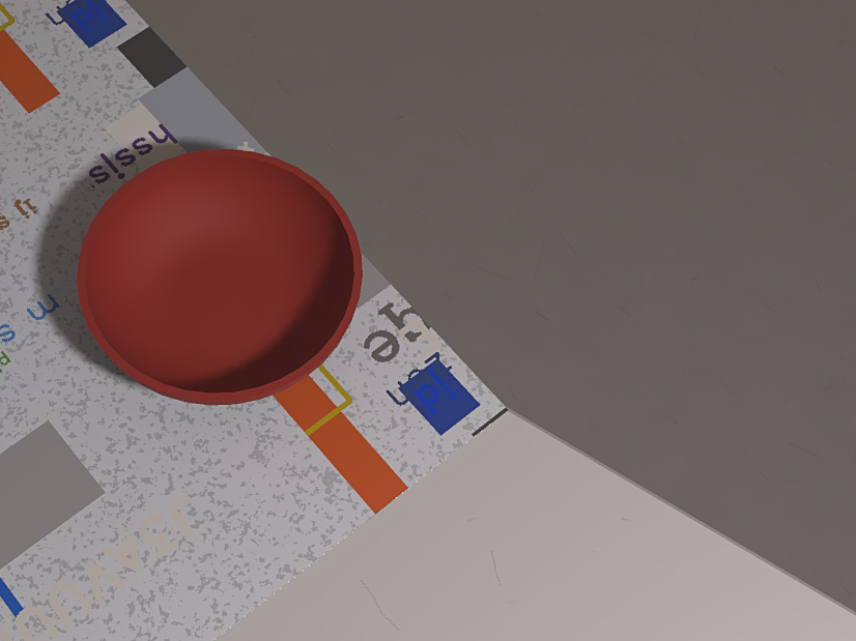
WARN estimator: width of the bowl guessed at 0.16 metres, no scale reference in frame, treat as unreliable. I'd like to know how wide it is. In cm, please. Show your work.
Distance from the camera ~ 50.7 cm
Edge pixels: (124, 372), (316, 180)
Span in pixels = sqrt((316 - 124)**2 + (372 - 180)**2) = 272 px
Focal length ~ 1420 px
Actual span = distance from the camera * span in pixels / focal length = 50.7 * 272 / 1420 = 9.7 cm
